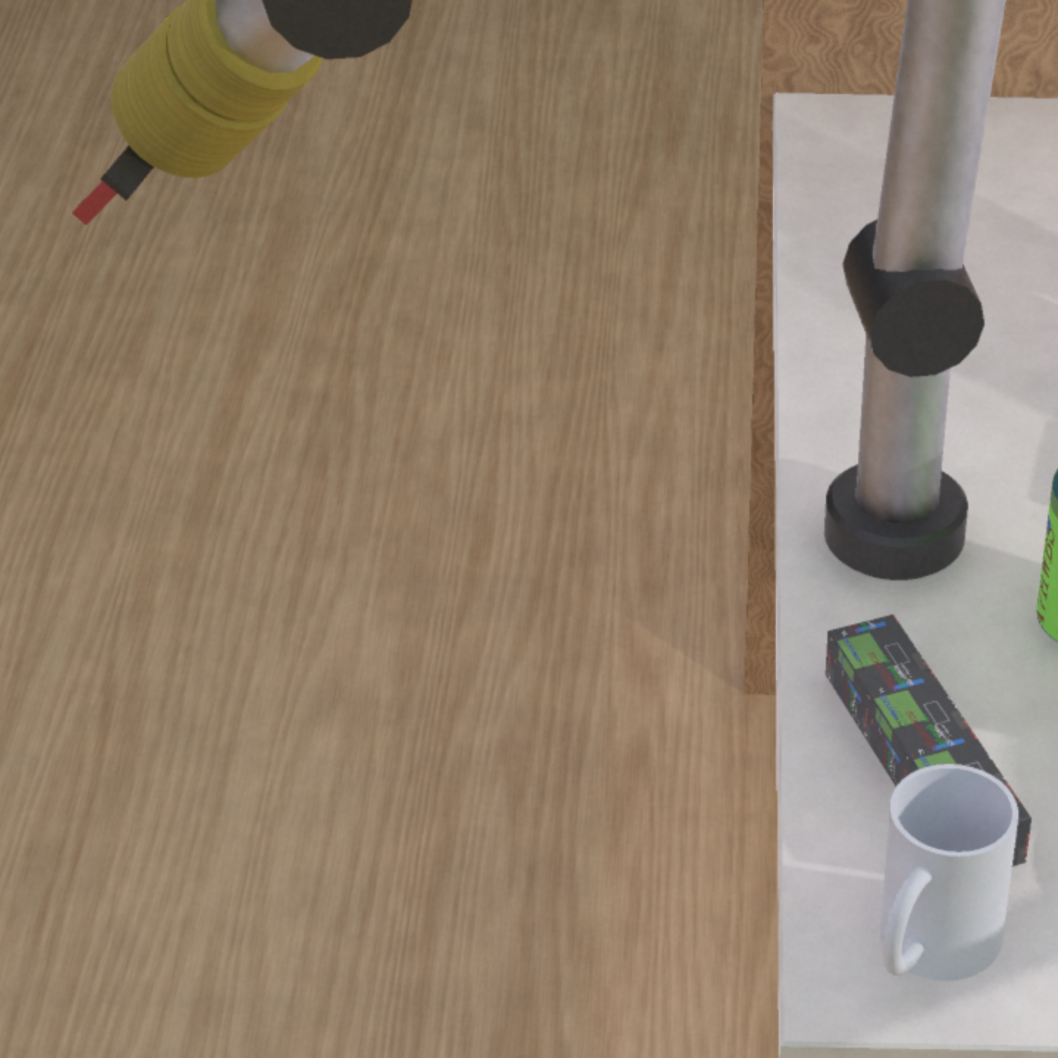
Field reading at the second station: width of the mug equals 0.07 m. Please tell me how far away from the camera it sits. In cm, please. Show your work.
True size ≈ 7.0 cm (given)
Opposite edges: (884, 865), (1010, 879)
Size in the image = √((1010 - 884)² + (879 - 865)²) = 127 px
Focal length ≈ 2510 px
Depth = focal length × true size / size in the image = 2510 × 7.0 / 127 = 138.3 cm
